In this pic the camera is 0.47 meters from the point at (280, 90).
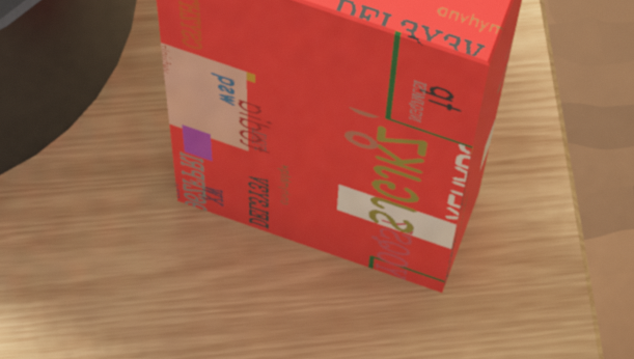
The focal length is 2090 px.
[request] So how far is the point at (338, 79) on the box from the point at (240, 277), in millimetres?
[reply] 105
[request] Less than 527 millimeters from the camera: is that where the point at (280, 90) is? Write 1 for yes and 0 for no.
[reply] 1
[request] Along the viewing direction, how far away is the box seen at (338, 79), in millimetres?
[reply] 454
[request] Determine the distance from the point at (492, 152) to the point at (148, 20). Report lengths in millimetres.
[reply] 101
